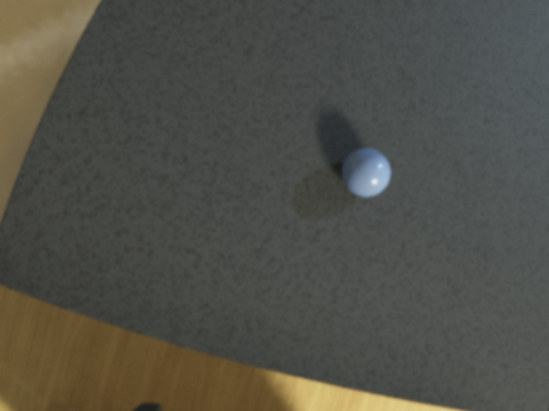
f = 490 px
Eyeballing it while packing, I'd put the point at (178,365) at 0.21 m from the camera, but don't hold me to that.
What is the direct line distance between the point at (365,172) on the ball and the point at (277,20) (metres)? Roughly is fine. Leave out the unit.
0.16
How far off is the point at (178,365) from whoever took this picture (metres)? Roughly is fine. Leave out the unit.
1.18
